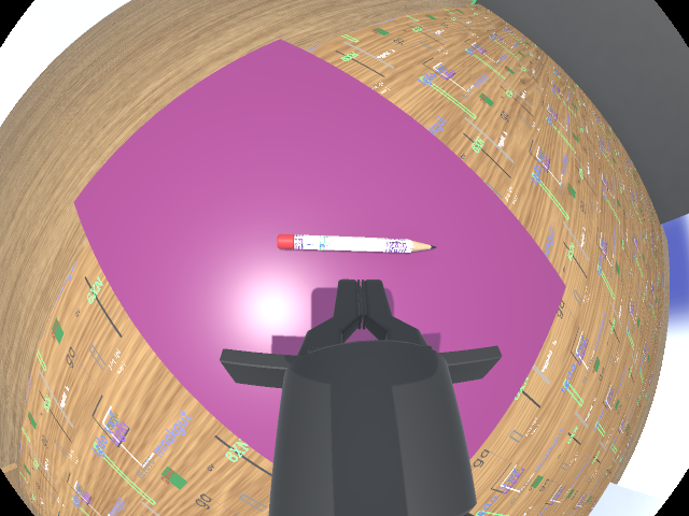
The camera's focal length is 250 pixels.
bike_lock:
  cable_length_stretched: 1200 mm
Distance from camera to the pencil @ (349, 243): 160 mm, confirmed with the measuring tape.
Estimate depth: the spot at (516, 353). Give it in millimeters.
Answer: 172 mm
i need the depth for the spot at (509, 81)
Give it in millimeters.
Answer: 270 mm
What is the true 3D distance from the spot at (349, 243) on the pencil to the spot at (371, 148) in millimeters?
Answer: 86 mm
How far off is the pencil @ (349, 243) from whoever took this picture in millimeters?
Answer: 160 mm
